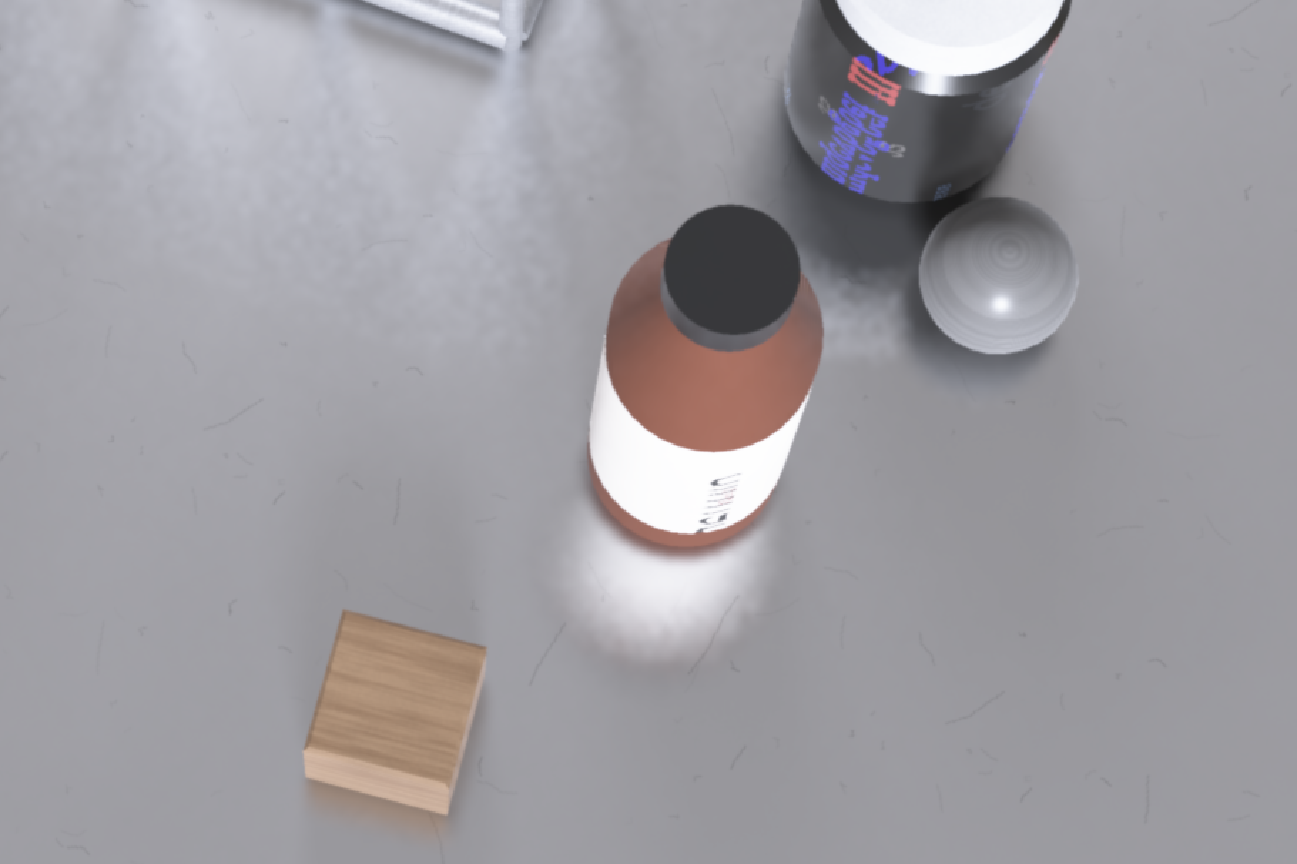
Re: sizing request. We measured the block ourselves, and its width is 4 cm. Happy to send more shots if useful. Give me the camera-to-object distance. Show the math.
Real span ≈ 4.0 cm, as given
Opposite edges: (319, 691), (467, 731)
Apparent span = √((467 - 319)² + (731 - 691)²) = 153 px
Focal length ≈ 4090 px
Depth = focal length · real span / apparent span = 4090 · 4.0 / 153 = 106.9 cm
